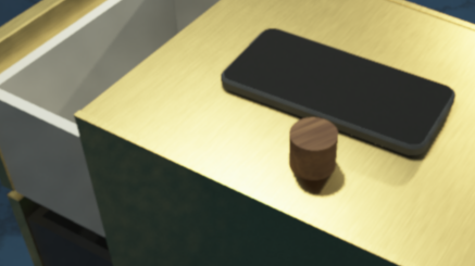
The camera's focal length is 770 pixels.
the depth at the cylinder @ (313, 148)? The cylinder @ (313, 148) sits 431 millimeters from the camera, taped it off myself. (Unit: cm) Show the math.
Depth ≈ 43.1 cm (from the question)
So the depth is 43.1 cm.
